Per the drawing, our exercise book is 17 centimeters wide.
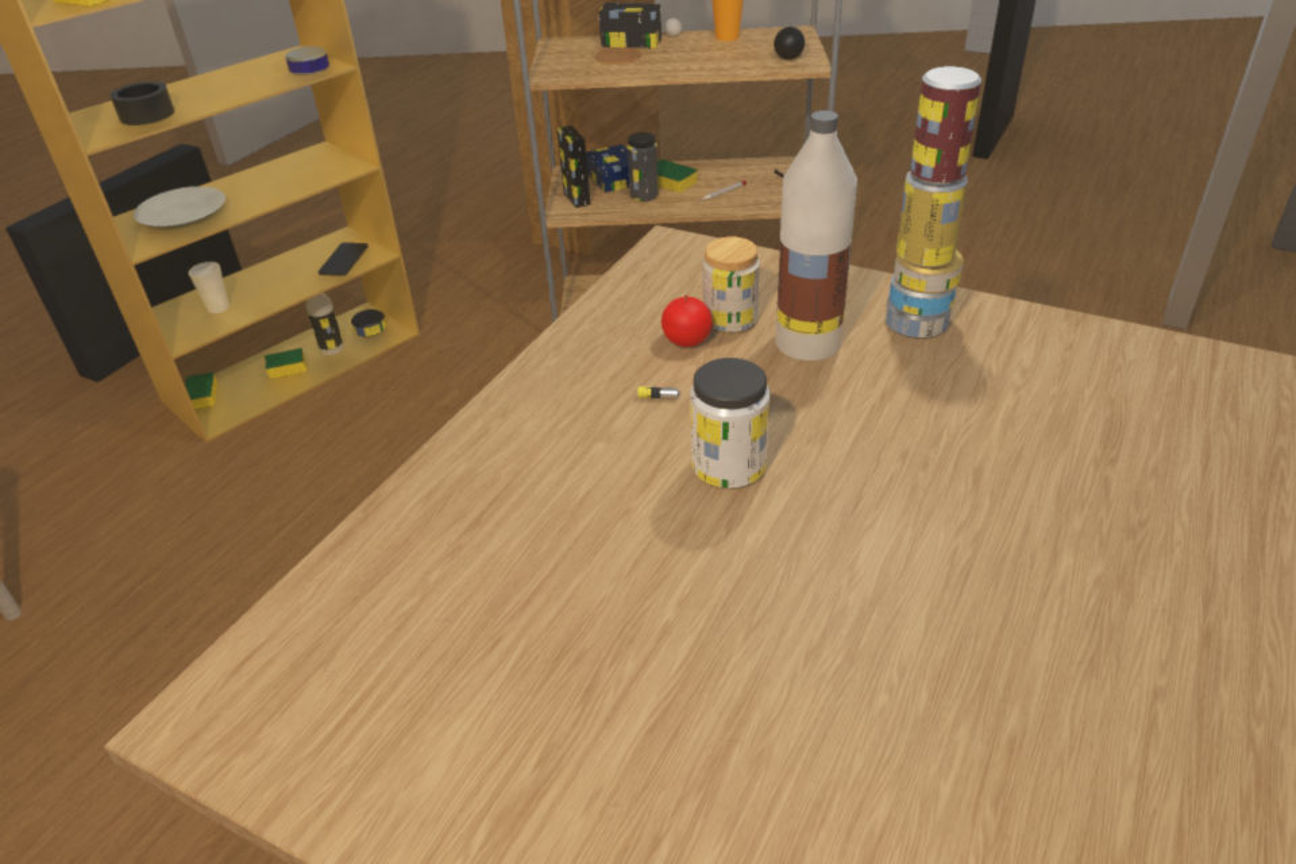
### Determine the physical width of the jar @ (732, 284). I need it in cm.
It's about 7.2 centimeters across.

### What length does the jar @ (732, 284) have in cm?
Estimated 12.6 centimeters.

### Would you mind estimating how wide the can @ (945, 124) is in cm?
Looks like 6.3 centimeters.

